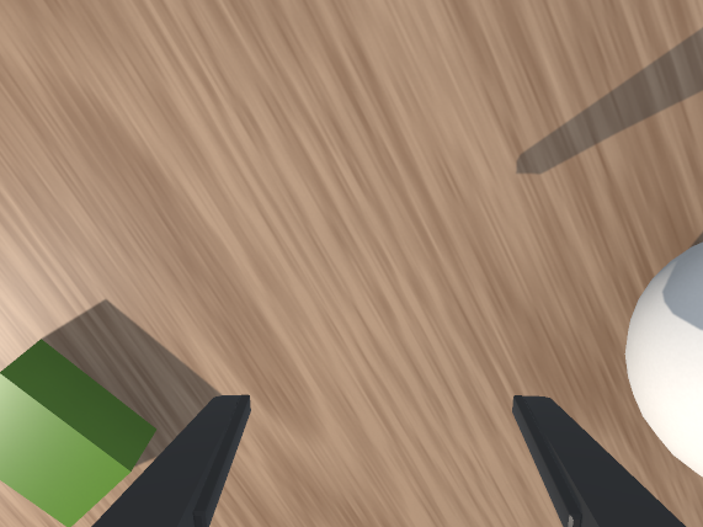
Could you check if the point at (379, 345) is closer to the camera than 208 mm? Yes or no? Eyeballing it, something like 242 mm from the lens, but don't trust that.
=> Yes.
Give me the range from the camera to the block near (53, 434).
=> 165 mm.
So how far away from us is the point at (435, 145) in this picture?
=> 150 mm.
